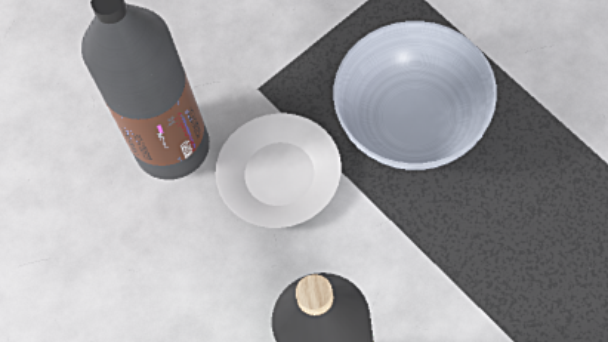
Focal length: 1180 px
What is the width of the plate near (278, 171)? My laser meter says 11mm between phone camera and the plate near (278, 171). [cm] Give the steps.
11mm can't be right, so I'll go by the picture.
Depth ≈ 134.2 cm
Edges: (216, 171), (339, 171)
Apparent size = 339 − 216 = 123 px
Real size = depth × apparent size / focal length = 134.2 × 123 / 1180 = 14.0 cm
